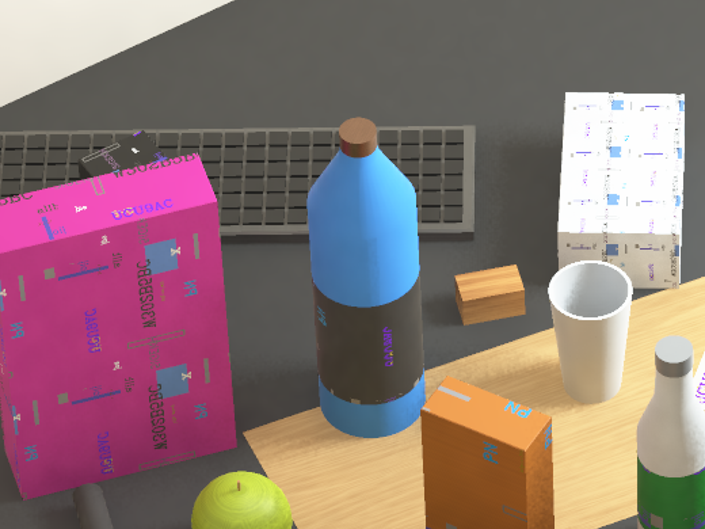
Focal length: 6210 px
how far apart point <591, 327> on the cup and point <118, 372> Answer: 0.39 metres
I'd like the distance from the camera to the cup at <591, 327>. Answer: 5.07 metres
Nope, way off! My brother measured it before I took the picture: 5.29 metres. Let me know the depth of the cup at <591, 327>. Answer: 5.29 metres
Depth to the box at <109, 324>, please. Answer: 5.2 metres
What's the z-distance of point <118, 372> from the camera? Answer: 5.24 metres
